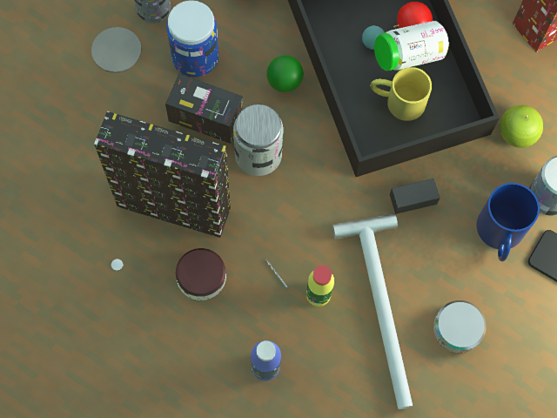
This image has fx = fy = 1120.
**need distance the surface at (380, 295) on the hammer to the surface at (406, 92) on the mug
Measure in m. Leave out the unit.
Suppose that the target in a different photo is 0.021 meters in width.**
0.39

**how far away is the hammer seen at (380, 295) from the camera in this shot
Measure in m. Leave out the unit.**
1.89

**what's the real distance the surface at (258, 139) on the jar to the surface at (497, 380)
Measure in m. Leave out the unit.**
0.57

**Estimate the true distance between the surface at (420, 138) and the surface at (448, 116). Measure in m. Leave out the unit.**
0.12

